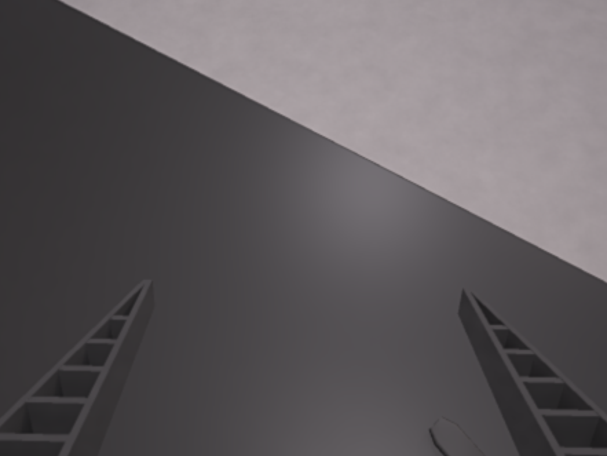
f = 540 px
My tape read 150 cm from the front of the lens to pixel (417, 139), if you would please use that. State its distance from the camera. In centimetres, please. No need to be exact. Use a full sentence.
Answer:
The depth of pixel (417, 139) is 150 cm.
